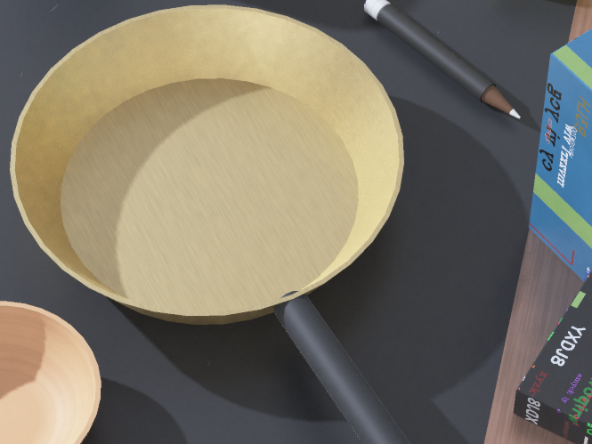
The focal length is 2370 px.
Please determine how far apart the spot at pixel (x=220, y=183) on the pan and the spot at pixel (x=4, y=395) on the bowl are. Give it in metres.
0.2 meters
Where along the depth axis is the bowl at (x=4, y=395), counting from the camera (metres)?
1.39 meters
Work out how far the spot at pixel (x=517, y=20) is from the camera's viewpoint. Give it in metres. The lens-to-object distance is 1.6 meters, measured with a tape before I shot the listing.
1.6 meters
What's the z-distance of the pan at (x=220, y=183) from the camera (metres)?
1.51 meters
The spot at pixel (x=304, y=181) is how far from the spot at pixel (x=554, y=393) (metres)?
0.23 meters
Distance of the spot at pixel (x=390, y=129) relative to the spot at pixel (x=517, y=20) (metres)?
0.16 meters
